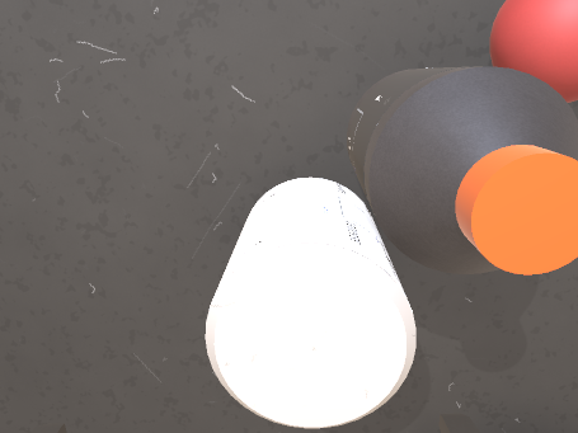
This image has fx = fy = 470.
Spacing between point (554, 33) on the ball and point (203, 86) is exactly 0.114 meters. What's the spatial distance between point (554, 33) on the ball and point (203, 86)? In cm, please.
11.4
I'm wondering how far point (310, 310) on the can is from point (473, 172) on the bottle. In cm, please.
5
